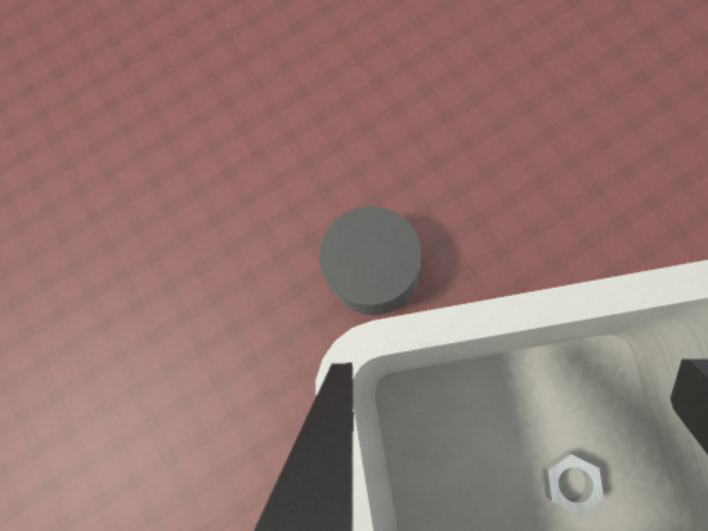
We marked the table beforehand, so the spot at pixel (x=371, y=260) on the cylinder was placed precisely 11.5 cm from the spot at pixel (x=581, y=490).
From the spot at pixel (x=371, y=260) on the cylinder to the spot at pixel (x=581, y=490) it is 11.5 cm.
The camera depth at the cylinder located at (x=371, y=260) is 20.6 cm.
